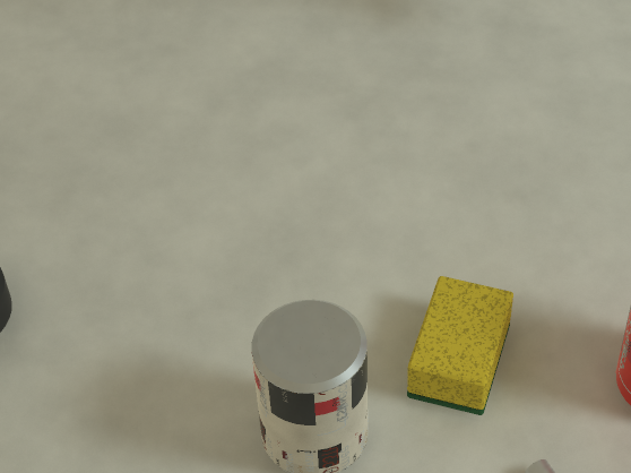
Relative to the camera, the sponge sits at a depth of 98 cm.
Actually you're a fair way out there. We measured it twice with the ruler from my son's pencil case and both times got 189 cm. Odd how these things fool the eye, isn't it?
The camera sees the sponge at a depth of 189 cm.
